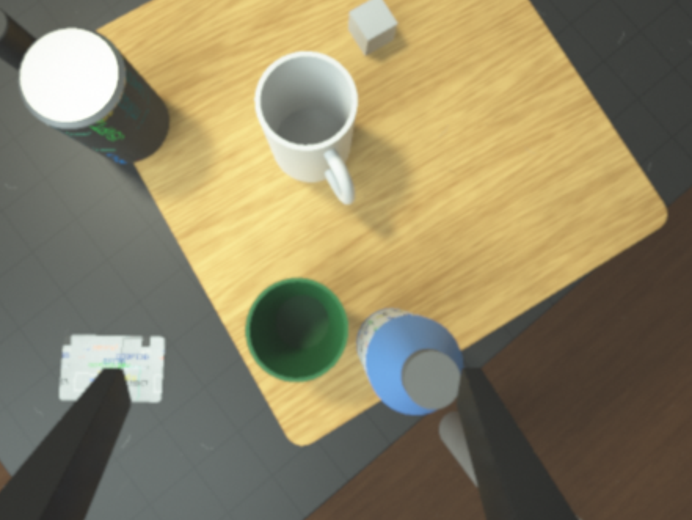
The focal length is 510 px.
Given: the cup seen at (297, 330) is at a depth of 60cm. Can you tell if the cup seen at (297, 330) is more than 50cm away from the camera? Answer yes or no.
yes
